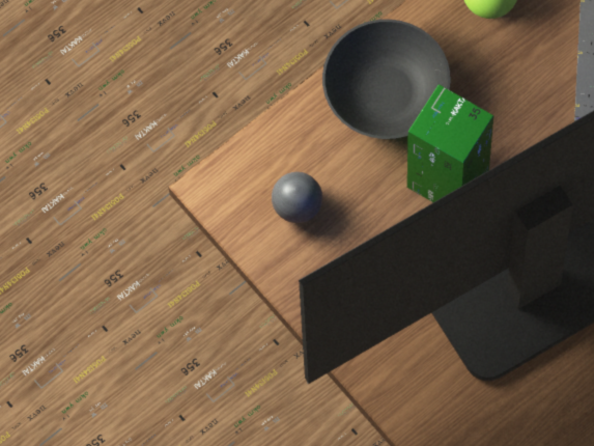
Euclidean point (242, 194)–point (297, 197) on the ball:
0.09 m
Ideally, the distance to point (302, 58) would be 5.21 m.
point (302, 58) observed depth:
5.11 m
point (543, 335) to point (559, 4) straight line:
0.39 m
